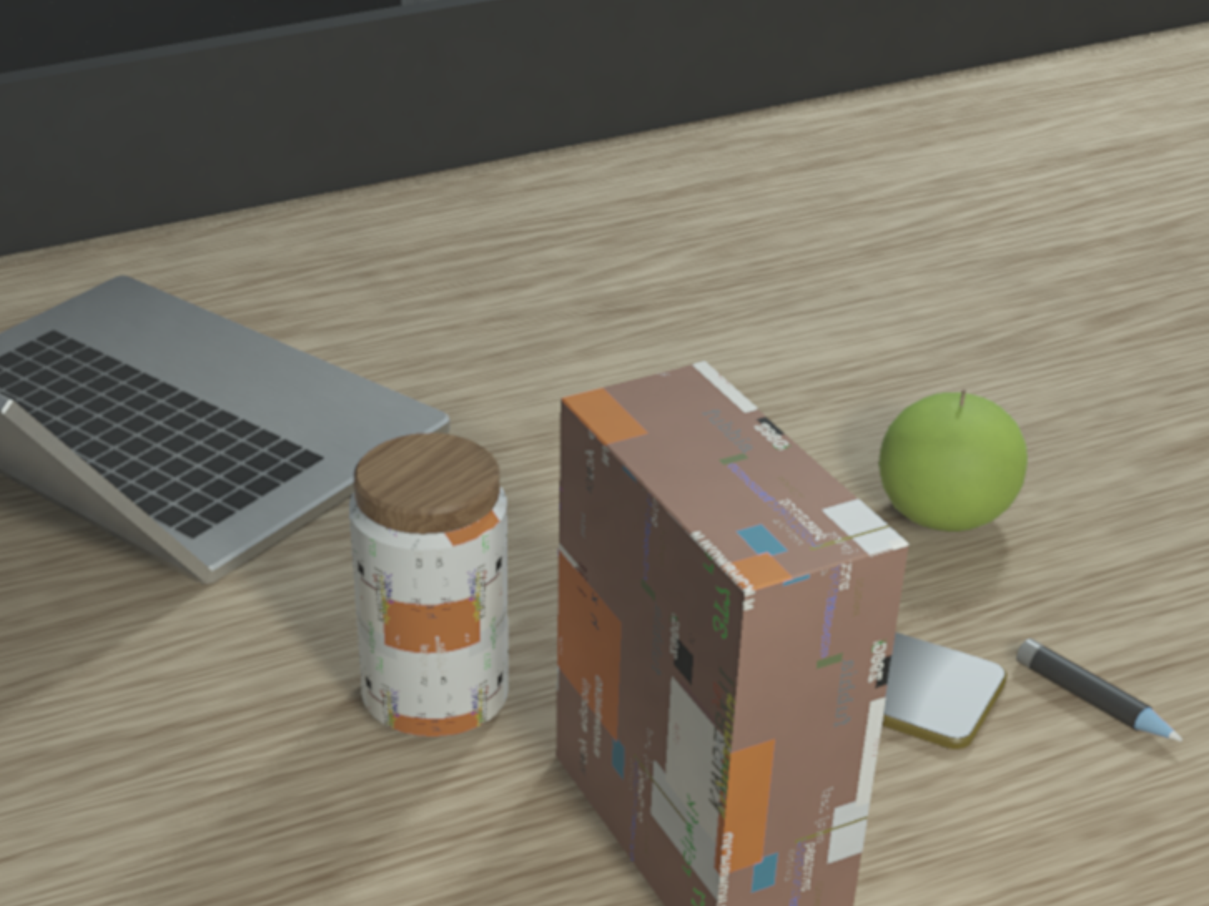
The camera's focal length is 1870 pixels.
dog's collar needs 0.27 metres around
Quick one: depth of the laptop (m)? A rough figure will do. Approx. 1.22 metres.
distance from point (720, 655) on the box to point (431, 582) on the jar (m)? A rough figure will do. Approx. 0.2 metres.
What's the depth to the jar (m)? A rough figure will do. Approx. 0.9 metres.
